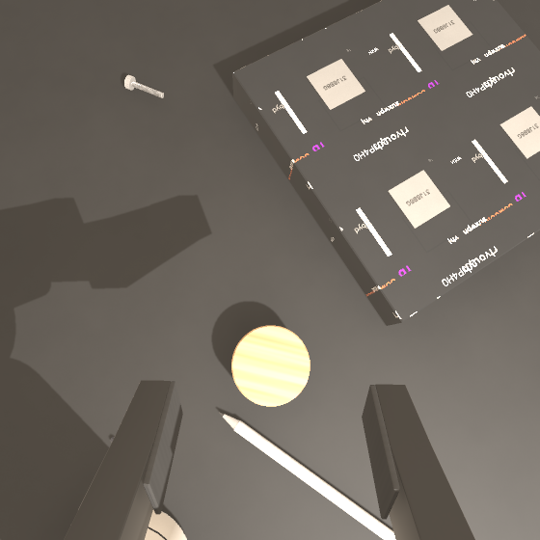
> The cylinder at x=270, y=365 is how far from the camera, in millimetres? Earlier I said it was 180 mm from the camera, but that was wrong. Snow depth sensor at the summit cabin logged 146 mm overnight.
228 mm.
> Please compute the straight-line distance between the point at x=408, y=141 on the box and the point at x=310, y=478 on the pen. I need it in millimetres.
228 mm.
